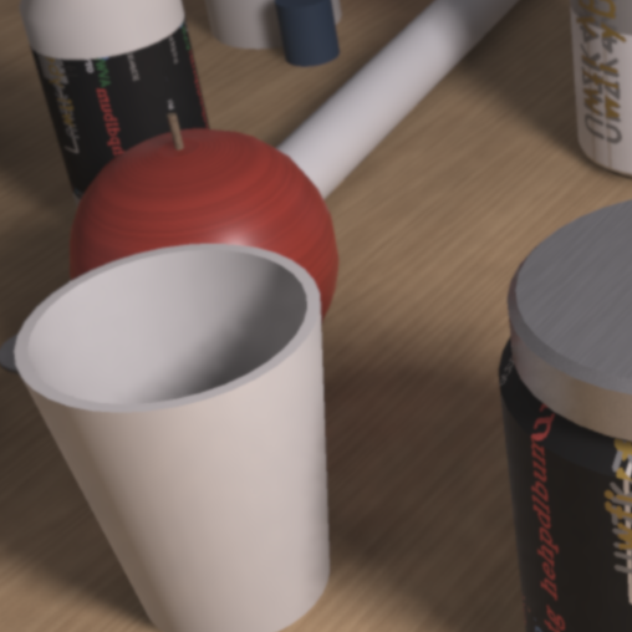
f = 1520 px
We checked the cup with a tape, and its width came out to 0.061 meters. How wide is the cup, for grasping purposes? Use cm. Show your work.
Actual size = 6.1 cm (from the question)
No estimate is needed, so the answer is 6.1 cm.
